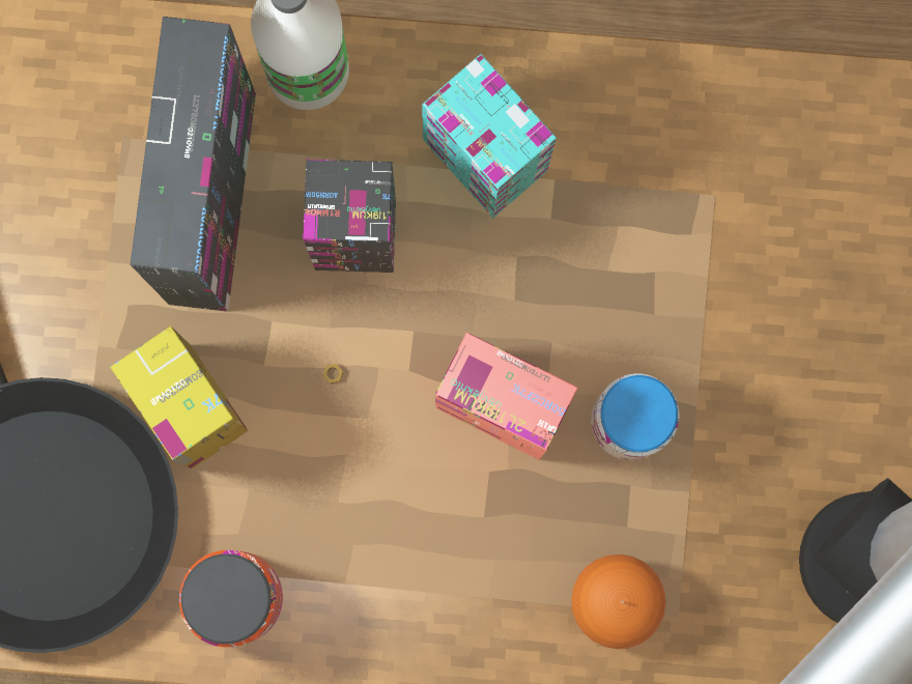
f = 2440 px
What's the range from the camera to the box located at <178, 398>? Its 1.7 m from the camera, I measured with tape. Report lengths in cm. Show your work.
Distance ~ 170.0 cm, as given
So the depth is 170.0 cm.
